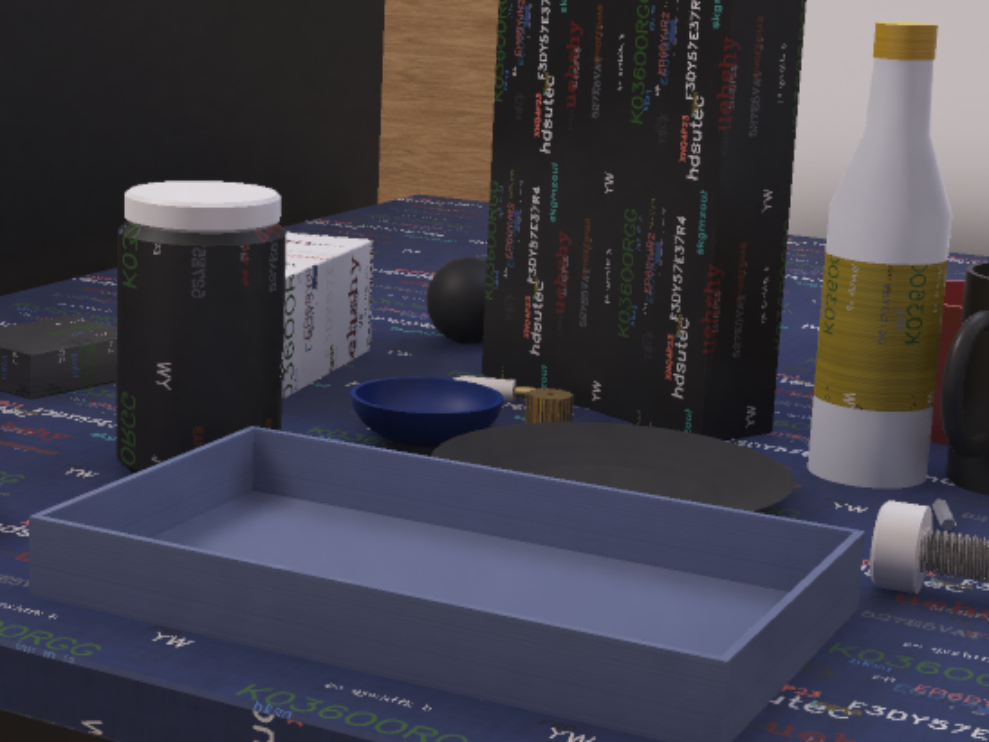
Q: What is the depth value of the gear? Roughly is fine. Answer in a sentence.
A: Its depth is about 114 cm.
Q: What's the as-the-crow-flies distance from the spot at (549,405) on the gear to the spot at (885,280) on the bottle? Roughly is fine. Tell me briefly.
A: Just about 20 cm.
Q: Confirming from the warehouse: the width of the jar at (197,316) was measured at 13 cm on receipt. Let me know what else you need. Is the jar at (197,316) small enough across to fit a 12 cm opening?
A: nope
